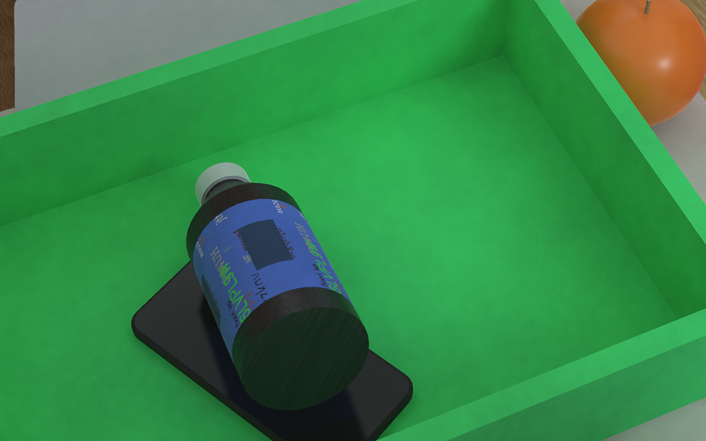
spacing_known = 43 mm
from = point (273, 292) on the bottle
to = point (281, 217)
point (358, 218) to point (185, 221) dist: 72 mm.
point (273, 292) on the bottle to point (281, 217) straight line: 43 mm.
